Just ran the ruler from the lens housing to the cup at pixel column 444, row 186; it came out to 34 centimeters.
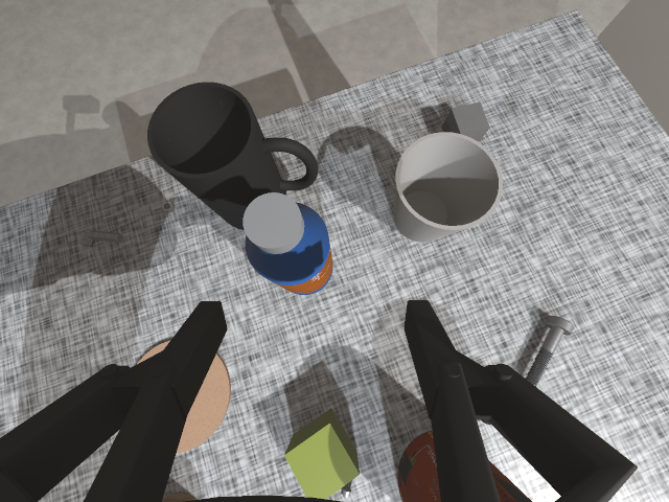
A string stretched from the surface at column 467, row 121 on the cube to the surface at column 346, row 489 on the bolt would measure 41.4 centimeters.
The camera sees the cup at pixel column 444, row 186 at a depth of 34 centimeters.
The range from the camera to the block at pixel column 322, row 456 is 26.4 centimeters.
